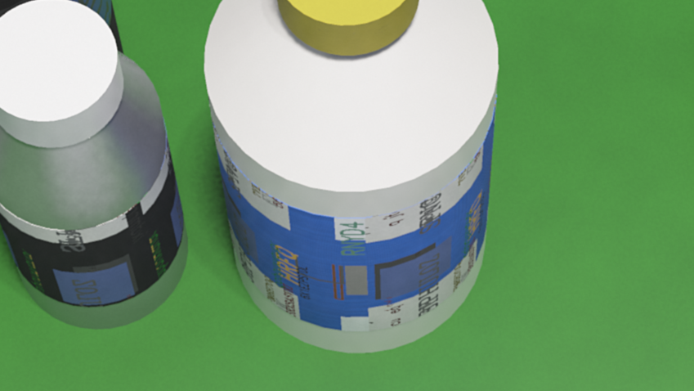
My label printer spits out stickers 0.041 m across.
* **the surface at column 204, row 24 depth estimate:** 0.641 m
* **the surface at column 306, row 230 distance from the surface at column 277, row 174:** 0.025 m
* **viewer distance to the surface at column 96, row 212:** 0.543 m
